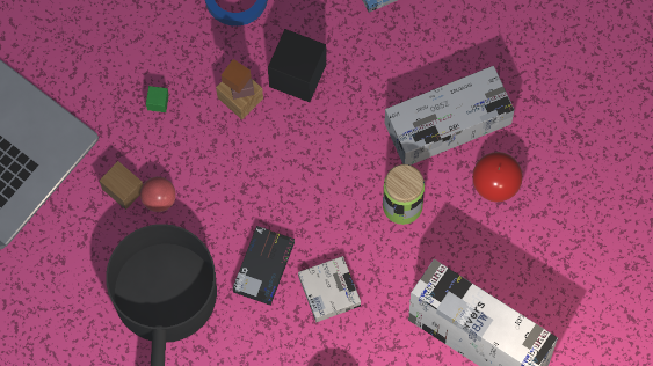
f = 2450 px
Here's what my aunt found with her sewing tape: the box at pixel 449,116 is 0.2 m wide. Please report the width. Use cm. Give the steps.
Real span: about 20.0 cm (given)
There's nothing to calculate: the width is 20.0 cm.
